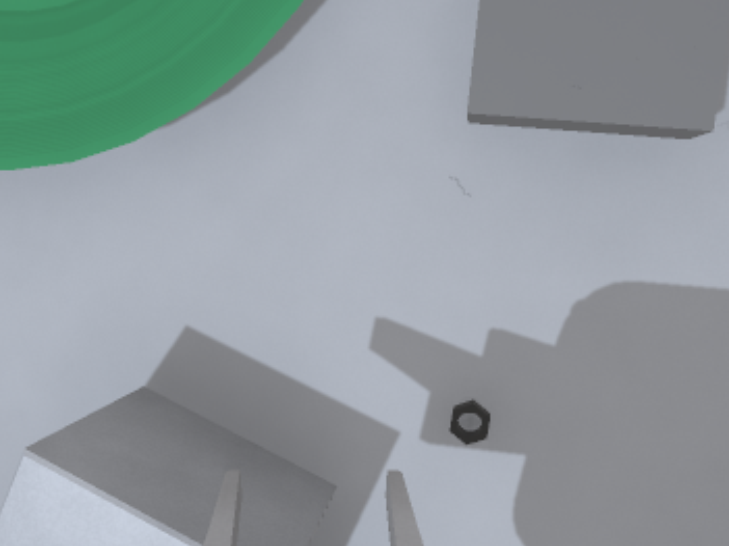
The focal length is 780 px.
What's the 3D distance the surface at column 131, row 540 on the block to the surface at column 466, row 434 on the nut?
89 millimetres.
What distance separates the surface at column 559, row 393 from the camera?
206 millimetres.
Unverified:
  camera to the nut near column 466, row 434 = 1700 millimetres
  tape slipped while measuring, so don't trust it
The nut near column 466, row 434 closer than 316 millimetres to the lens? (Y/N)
Y.
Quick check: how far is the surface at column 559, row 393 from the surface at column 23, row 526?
132 millimetres.
